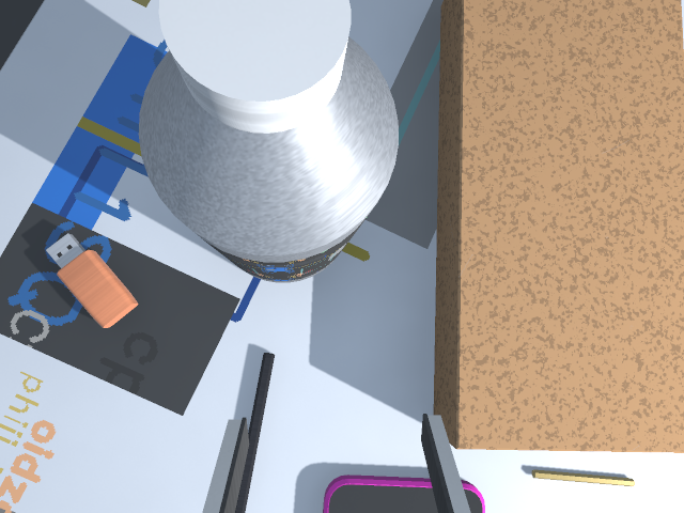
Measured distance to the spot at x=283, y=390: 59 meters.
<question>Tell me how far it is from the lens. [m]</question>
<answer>59 meters can't be right. It looks like about 0.218 meters.</answer>
